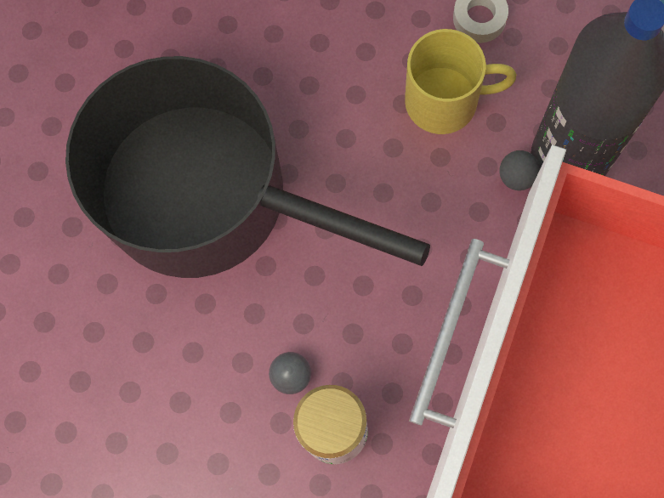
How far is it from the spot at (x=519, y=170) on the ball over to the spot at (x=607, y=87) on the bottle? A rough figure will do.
21 cm
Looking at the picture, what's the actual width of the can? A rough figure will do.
7 cm
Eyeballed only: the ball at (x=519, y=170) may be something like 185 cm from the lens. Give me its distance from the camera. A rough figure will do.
102 cm
